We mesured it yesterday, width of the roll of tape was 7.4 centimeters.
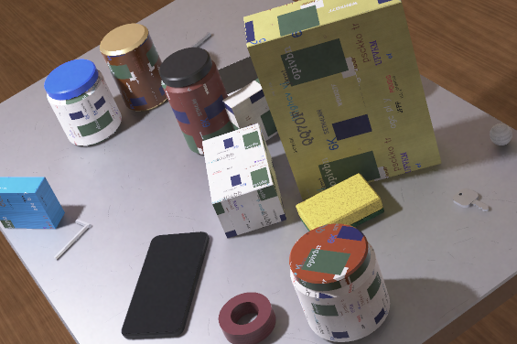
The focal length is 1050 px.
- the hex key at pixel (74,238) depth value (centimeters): 169.7
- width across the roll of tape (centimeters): 7.4
